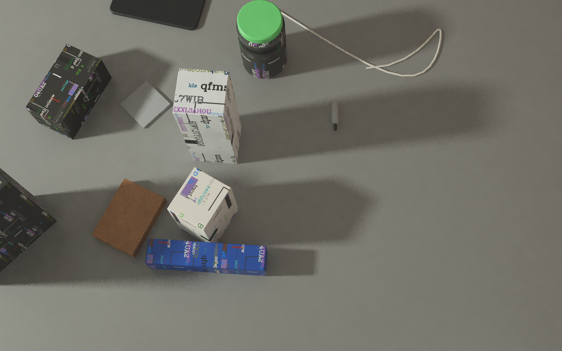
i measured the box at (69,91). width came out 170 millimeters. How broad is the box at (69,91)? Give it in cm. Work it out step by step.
Physical span ≈ 17.0 cm (from the question)
There's nothing to calculate: the width is 17.0 cm.
